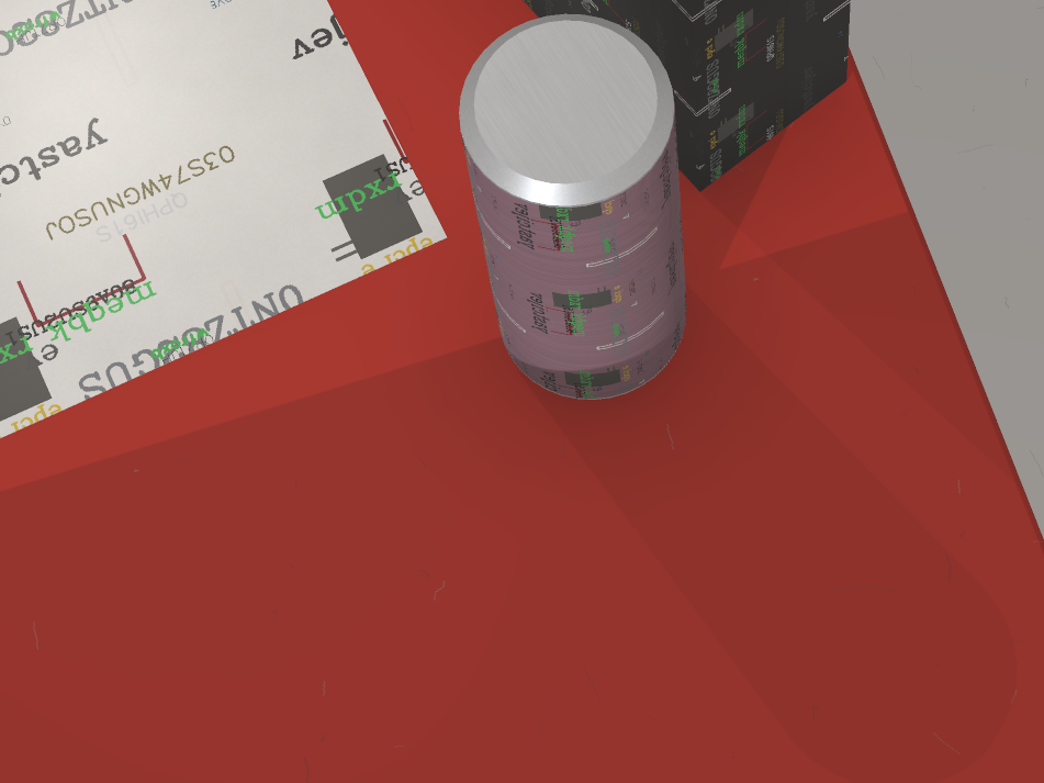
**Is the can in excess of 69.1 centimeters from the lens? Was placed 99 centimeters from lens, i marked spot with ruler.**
Yep

